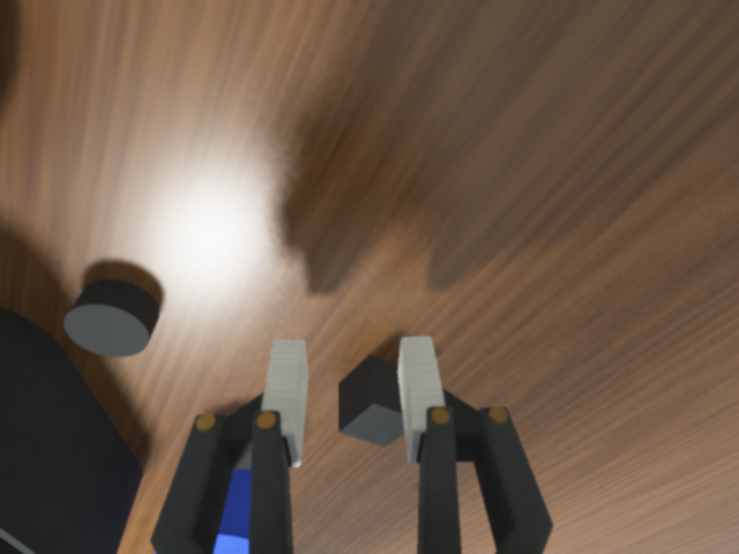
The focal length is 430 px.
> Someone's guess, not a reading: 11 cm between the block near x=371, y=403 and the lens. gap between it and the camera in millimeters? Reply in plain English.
Estimated at 158 mm.
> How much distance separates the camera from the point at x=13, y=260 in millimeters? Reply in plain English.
I'd say 134 mm.
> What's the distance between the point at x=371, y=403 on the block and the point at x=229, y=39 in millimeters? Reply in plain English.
121 mm
